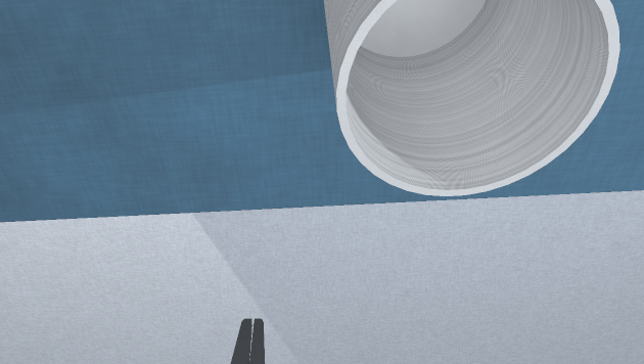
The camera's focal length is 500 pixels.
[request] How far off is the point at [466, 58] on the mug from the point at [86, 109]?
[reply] Approx. 211 mm.
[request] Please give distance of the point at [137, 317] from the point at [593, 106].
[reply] Approx. 1442 mm.
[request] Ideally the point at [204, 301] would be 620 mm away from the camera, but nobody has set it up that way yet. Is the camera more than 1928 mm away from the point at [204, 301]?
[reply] No.
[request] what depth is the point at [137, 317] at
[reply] Approx. 1402 mm.
